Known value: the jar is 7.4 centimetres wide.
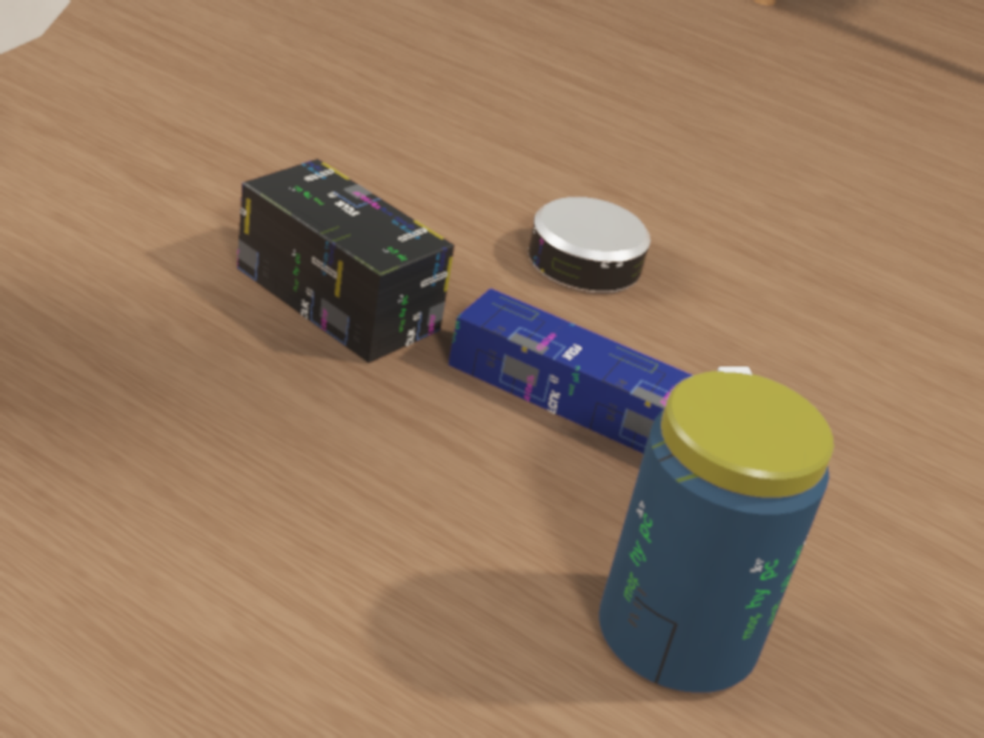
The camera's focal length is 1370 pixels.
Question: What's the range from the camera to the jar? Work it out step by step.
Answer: Physical size = 7.4 cm, as given
Endpoints: (629, 503), (797, 559)
Size in the image = sqrt((797 - 629)^2 + (559 - 503)^2) = 177 px
Distance from the camera = focal length * physical size / size in the image = 1370 * 7.4 / 177 = 57.3 cm
